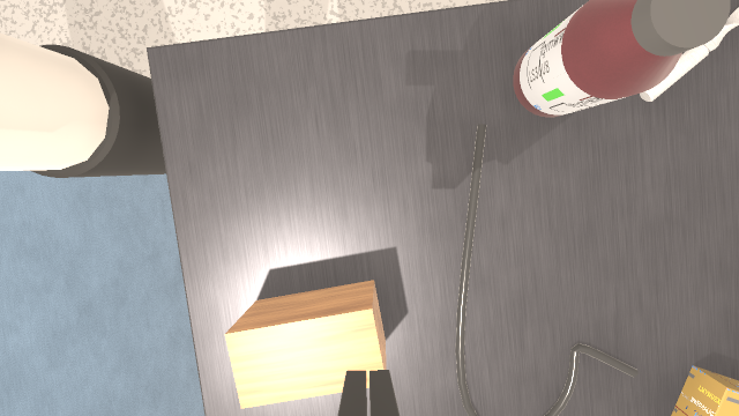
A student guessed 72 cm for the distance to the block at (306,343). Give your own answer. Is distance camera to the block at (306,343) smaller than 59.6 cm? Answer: Yes
